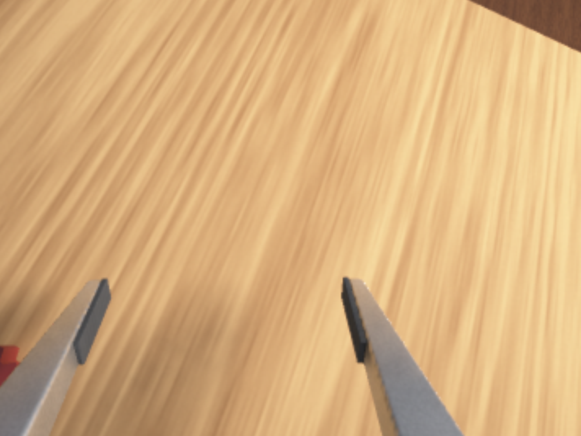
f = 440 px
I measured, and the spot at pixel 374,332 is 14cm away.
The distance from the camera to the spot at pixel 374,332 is 14cm.
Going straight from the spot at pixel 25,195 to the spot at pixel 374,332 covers 15.2cm.
